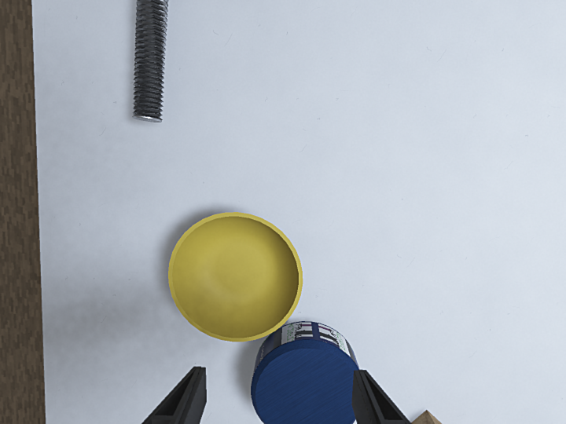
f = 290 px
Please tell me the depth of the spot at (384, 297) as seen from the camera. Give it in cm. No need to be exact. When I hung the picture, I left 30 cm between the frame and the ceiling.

The depth at the spot at (384, 297) is 24 cm.

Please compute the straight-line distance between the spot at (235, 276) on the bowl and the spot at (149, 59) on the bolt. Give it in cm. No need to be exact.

Measured in 3D, the distance from the spot at (235, 276) on the bowl to the spot at (149, 59) on the bolt is 17 cm.

